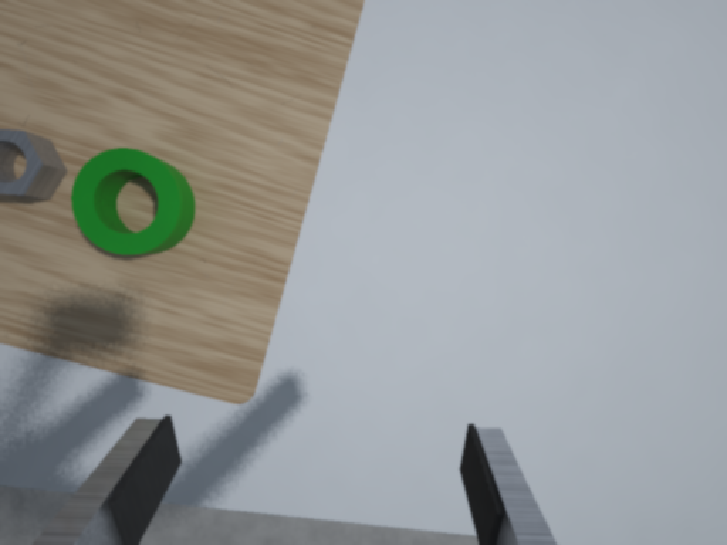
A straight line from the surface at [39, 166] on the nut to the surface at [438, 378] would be 0.241 m long.
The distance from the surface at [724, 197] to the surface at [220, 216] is 0.296 m.
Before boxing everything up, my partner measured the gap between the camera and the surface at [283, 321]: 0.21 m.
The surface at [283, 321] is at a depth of 0.21 m.
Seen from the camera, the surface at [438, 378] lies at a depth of 0.216 m.
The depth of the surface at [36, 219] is 0.199 m.
